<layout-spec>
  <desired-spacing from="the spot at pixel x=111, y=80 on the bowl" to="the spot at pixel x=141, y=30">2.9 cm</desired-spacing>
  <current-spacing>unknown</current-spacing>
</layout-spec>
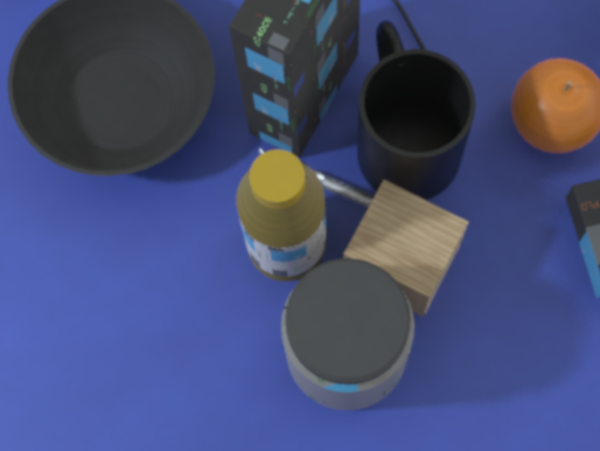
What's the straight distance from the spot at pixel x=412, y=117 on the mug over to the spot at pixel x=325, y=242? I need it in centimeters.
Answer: 10.9 cm
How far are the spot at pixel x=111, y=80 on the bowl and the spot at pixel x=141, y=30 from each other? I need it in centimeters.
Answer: 3.9 cm
